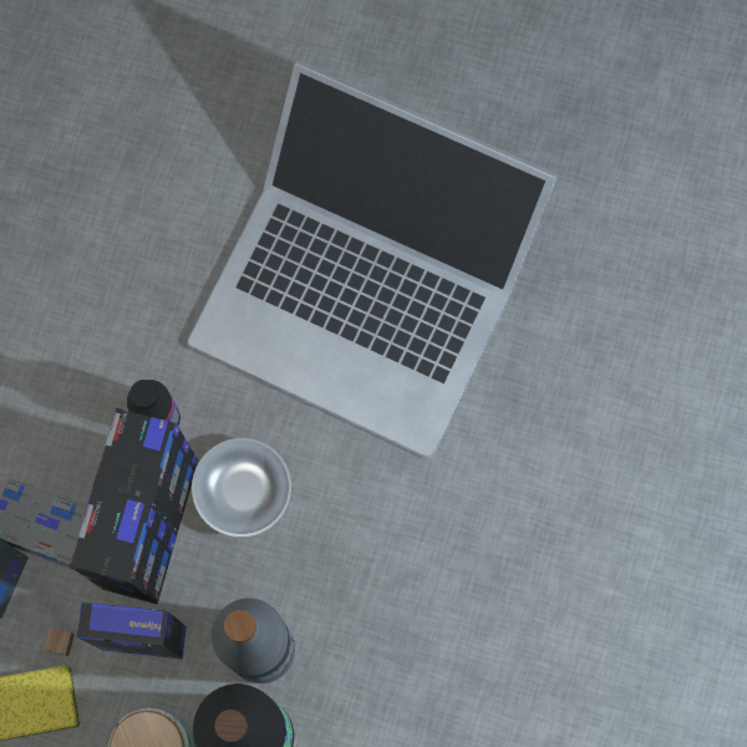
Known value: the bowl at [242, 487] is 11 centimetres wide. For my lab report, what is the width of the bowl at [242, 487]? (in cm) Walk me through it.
Actual size ~ 11.0 cm (given)
There's nothing to calculate: the width is 11.0 cm.
